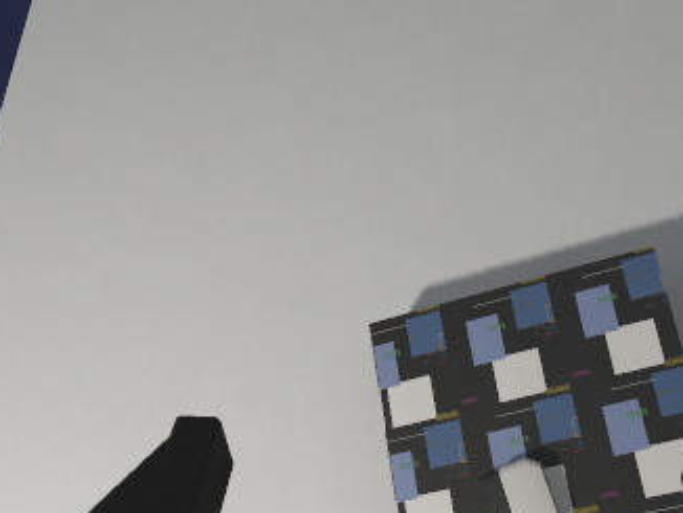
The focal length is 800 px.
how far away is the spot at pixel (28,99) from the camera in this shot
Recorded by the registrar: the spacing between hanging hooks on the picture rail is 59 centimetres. 65.4 centimetres from the camera.
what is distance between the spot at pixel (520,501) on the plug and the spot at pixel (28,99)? Approximately 49.2 centimetres.
